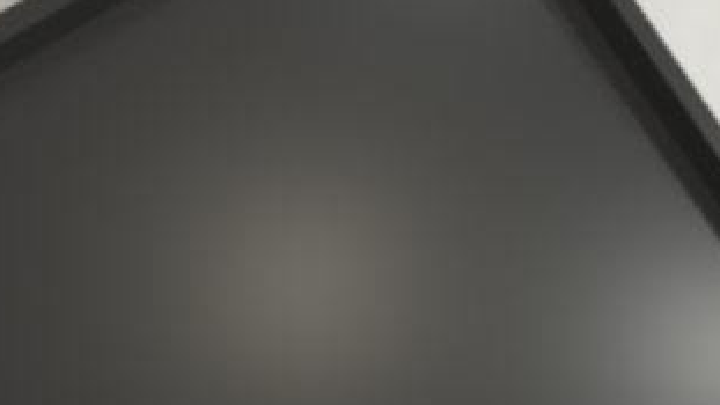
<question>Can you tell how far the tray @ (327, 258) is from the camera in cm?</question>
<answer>It's roughly 23.2 cm from the lens.</answer>
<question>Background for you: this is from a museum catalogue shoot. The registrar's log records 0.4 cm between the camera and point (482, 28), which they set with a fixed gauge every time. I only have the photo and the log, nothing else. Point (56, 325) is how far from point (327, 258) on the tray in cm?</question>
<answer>~8.6 cm</answer>
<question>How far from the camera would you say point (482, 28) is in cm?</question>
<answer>That 0.4 cm doesn't fit this picture. I'd estimate 24.8 cm.</answer>
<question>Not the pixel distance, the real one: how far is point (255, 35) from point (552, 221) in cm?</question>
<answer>Around 12.2 cm, point to point.</answer>
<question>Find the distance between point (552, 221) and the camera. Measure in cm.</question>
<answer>24.2 cm, roughly.</answer>
